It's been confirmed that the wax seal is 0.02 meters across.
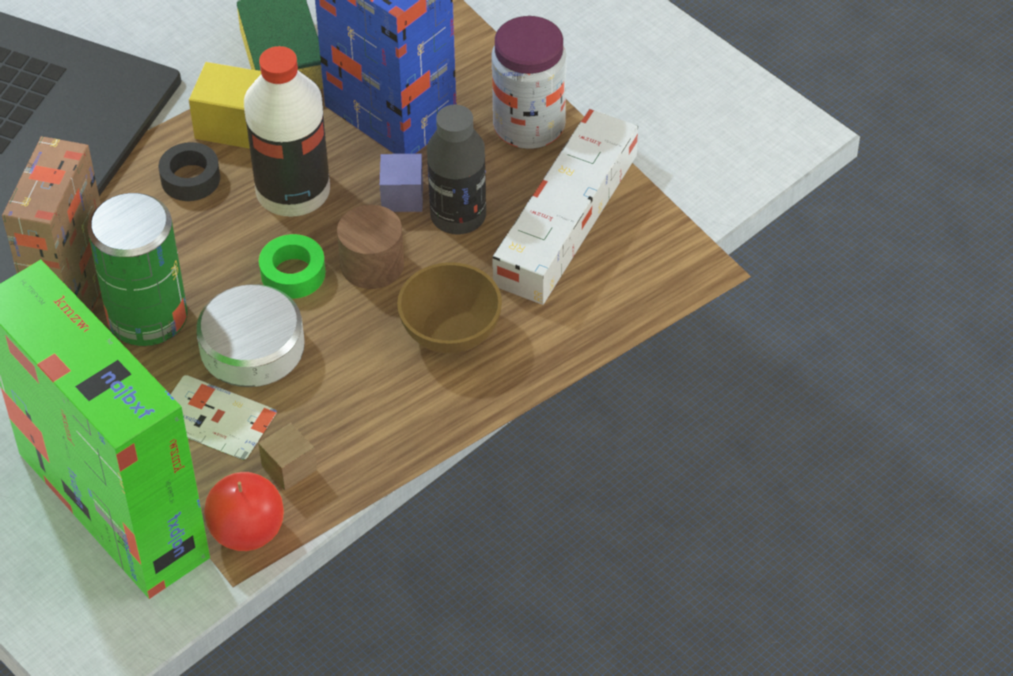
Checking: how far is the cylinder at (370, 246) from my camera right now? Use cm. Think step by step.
True size ≈ 5.2 cm
Edges: (339, 249), (402, 244)
Apparent size = √((402 - 339)² + (249 - 244)²) = 63 px
Focal length ≈ 2470 px
Depth = focal length · true size / apparent size = 2470 · 5.2 / 63 = 203.9 cm
